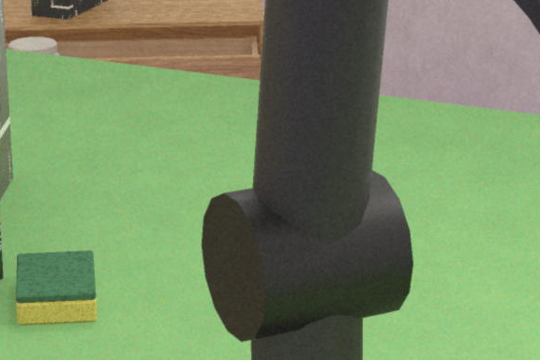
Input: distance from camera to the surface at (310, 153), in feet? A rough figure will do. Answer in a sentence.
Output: Its depth is about 4ft.
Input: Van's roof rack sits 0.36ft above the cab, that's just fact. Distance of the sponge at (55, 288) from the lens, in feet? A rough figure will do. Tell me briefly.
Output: Looks like 6ft.
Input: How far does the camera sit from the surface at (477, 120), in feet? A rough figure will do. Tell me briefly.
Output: About 7ft.
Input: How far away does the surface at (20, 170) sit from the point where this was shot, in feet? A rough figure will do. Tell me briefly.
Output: 7ft.
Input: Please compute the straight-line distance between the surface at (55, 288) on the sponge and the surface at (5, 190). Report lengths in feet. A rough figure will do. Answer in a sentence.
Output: The distance is about 1ft.
